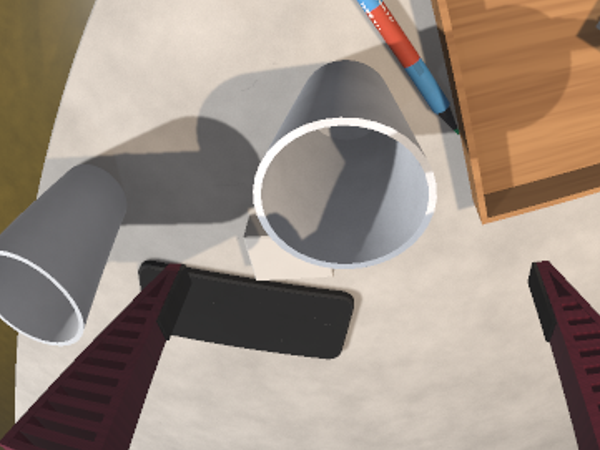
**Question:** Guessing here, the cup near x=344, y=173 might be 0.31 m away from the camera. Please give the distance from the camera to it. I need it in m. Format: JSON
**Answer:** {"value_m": 0.239}

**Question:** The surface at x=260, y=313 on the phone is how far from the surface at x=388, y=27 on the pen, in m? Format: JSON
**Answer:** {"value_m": 0.221}

